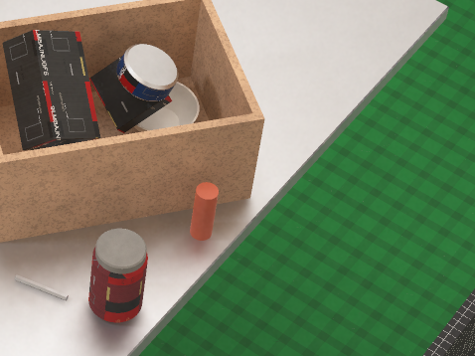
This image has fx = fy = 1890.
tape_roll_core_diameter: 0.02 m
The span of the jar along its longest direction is 0.13 m.
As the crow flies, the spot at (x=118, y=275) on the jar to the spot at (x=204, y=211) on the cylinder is 0.2 m.
